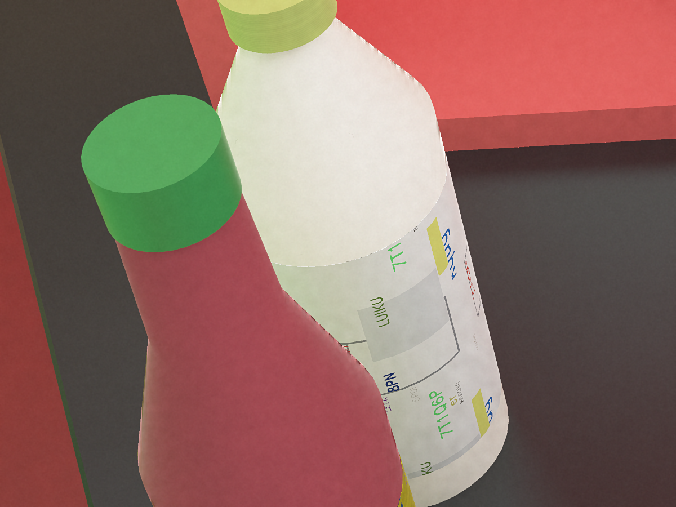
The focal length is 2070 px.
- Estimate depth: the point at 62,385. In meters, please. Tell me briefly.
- The depth of the point at 62,385 is 0.714 meters.
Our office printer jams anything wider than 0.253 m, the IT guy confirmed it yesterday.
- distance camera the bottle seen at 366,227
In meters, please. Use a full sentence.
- The distance between the lens and the bottle seen at 366,227 is 0.56 meters.
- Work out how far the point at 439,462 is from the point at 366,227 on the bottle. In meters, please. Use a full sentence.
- Measured point to point, the point at 366,227 on the bottle and the point at 439,462 are 0.101 meters apart.
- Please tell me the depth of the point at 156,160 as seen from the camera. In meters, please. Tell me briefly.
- The point at 156,160 sits 0.423 meters from the camera.
